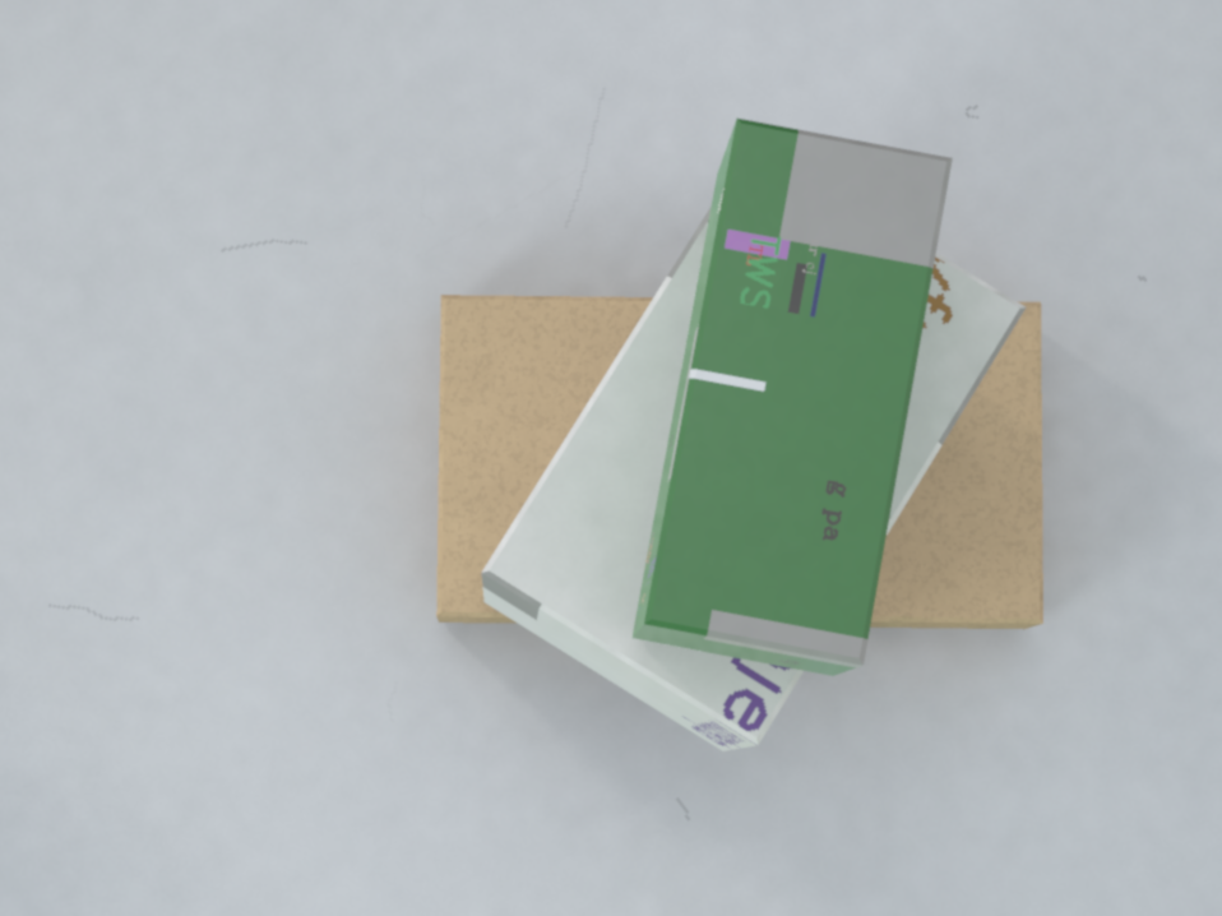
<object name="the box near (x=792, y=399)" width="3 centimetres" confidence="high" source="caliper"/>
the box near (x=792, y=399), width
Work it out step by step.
True span ≈ 3.0 cm (from the question)
No estimate is needed, so the answer is 3.0 cm.
